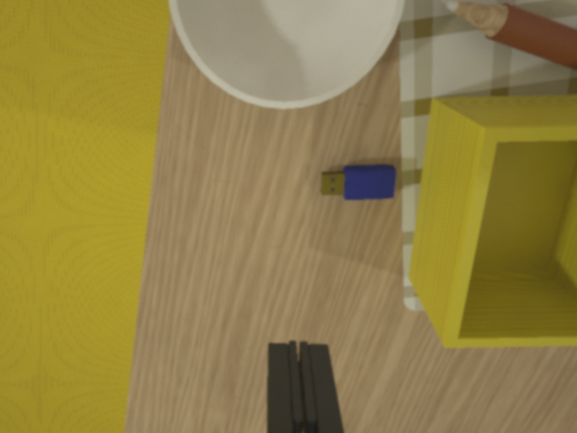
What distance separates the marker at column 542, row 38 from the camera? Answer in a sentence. It's roughly 19.1 centimeters from the lens.
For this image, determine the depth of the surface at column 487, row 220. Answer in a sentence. Its depth is about 24.7 centimeters.
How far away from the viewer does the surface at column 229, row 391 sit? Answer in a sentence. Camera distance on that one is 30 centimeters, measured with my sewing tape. The camera is 30 centimeters from the surface at column 229, row 391.
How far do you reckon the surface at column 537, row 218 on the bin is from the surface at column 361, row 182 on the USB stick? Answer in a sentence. I get 10.3 centimeters.
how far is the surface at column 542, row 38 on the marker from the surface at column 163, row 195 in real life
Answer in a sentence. It comes to 19.5 centimeters.
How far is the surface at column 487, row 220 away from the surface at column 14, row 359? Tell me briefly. 140 centimeters
